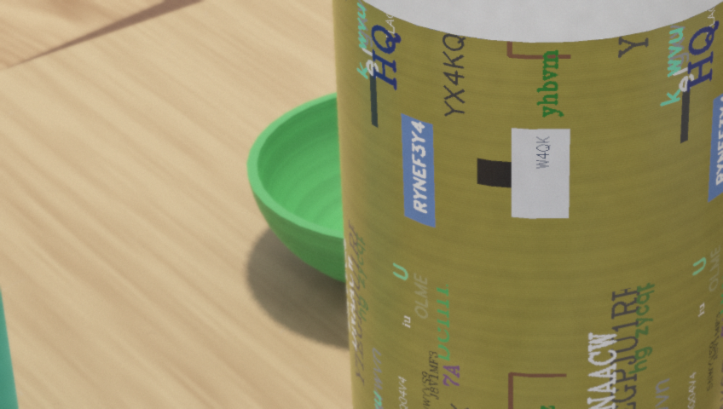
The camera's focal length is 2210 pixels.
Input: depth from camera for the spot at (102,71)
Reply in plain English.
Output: Estimated at 74.3 cm.
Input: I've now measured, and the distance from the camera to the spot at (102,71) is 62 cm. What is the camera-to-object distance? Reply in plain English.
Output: Depth: 62 cm.
